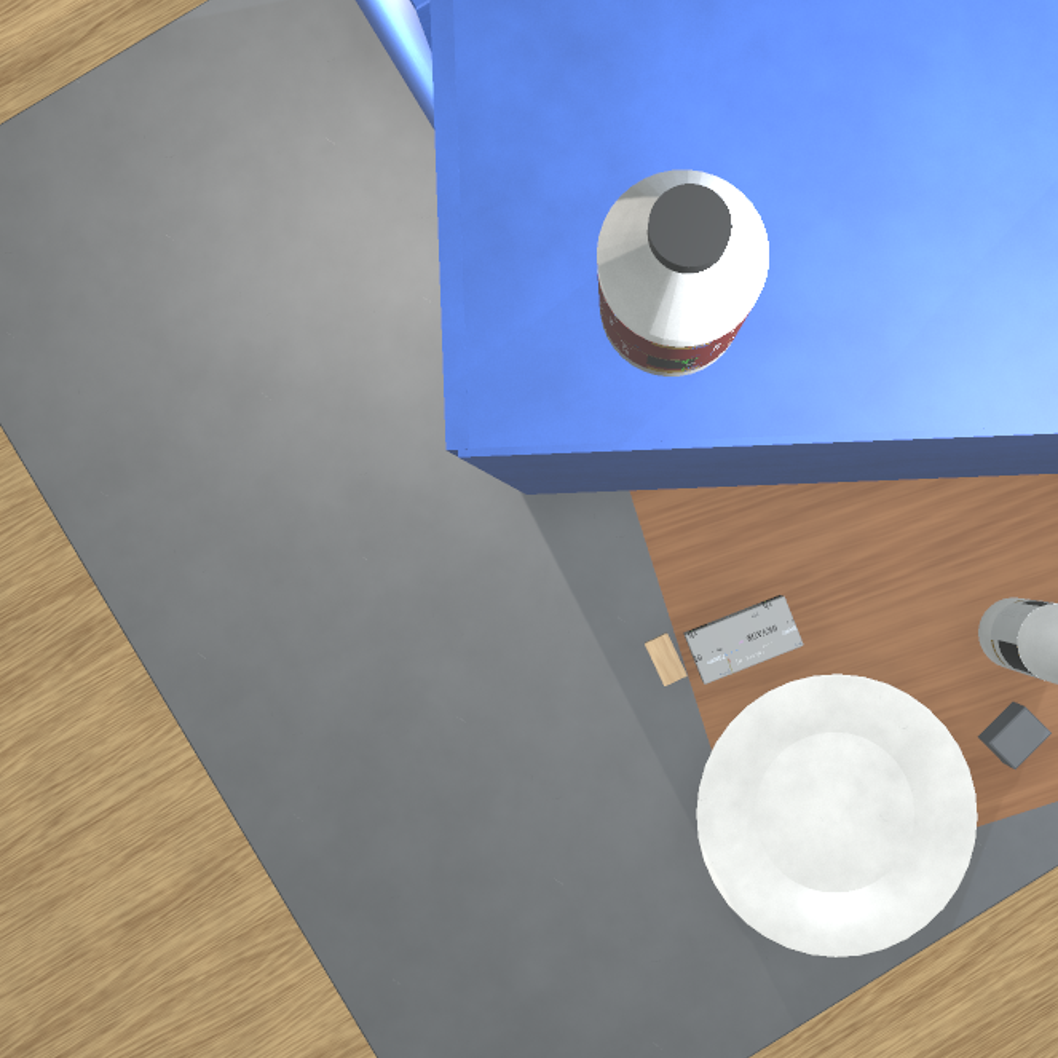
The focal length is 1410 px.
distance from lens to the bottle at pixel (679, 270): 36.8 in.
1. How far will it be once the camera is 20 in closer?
16.8 in
